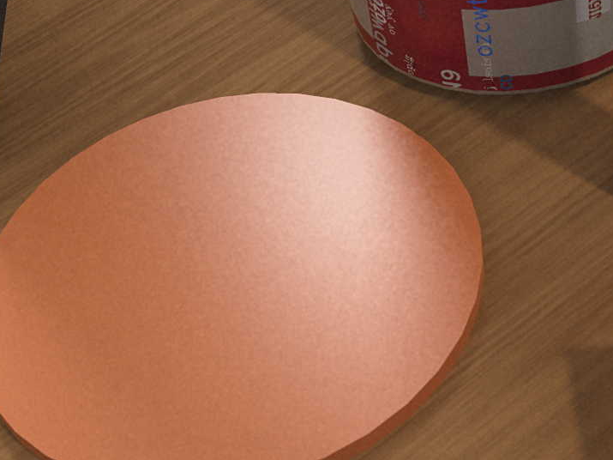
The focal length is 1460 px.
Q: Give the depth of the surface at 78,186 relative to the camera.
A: 30.6 cm
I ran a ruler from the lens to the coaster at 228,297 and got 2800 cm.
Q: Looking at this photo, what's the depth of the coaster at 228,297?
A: Roughly 27.7 cm. The 2800 cm figure must have the wrong number or unit.
